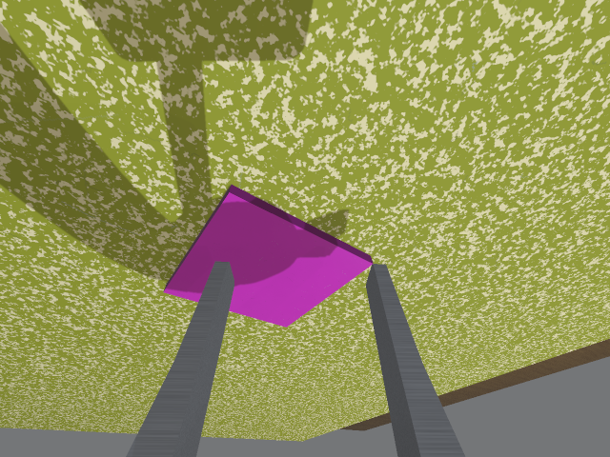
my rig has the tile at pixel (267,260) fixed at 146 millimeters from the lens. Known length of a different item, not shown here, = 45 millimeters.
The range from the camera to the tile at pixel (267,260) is 146 millimeters.
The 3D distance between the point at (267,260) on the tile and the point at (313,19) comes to 106 millimeters.
